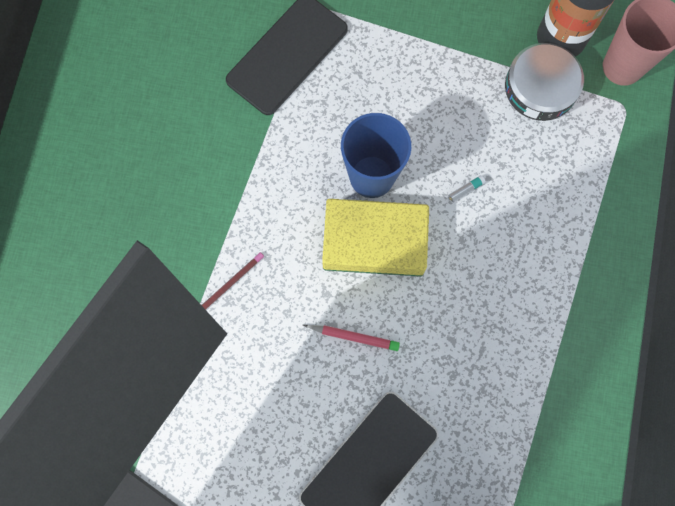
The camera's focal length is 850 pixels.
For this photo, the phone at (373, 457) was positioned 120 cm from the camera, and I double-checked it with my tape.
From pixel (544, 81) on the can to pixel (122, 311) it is 85.8 cm.
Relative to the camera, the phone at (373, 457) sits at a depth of 120 cm.
